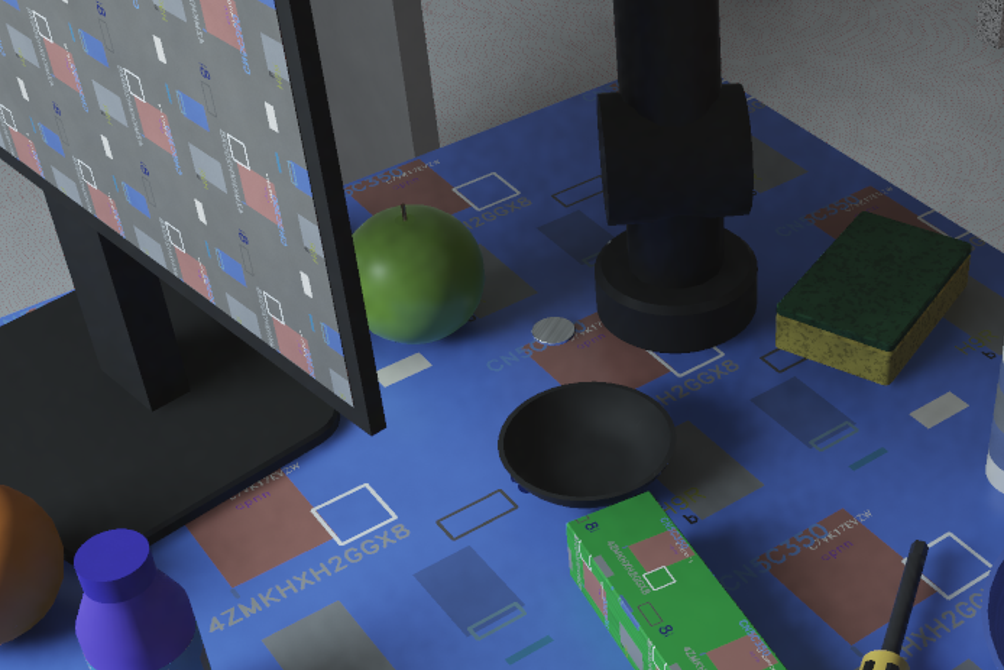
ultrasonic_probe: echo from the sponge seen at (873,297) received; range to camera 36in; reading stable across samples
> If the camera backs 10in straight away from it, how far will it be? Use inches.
46in
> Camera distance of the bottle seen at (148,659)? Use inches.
~26in
